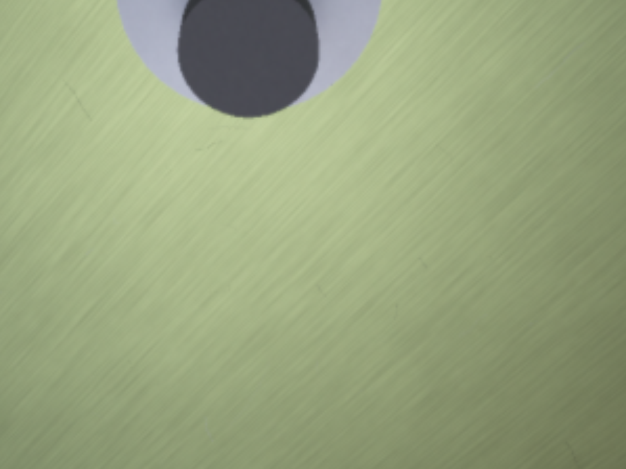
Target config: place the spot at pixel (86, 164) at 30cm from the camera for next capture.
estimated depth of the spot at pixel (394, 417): 45.1cm
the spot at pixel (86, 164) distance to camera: 38.1cm
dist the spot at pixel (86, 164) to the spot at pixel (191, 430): 13.3cm
